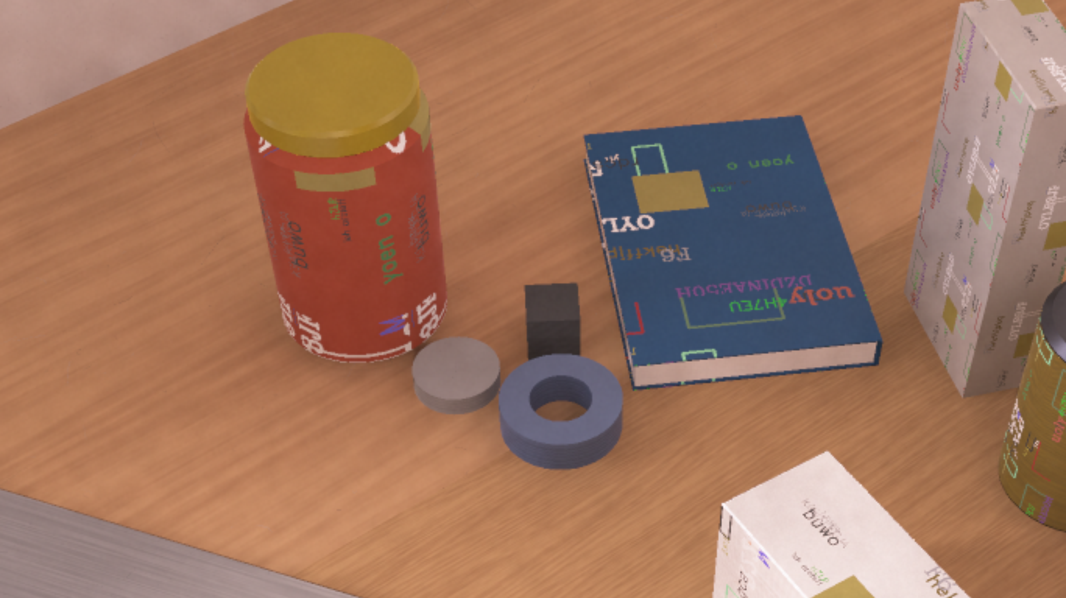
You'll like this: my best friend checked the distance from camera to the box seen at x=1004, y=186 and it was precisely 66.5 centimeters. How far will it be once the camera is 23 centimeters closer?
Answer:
43.5 centimeters.
